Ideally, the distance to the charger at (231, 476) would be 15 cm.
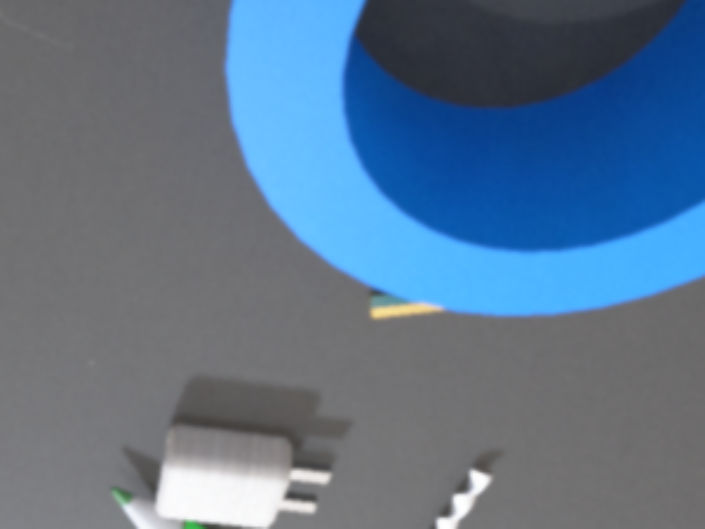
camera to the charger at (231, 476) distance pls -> Roughly 27.2 cm from the viewpoint.
